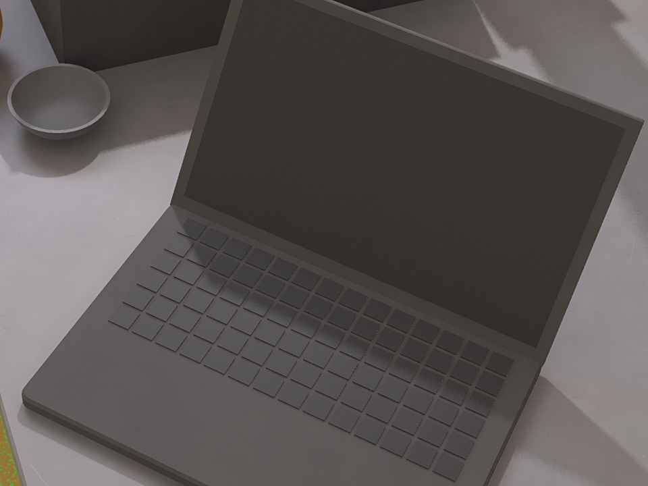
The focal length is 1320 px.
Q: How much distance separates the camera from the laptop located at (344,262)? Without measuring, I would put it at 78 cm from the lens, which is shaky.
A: Roughly 96.3 cm
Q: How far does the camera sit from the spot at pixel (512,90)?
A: Roughly 89.7 cm
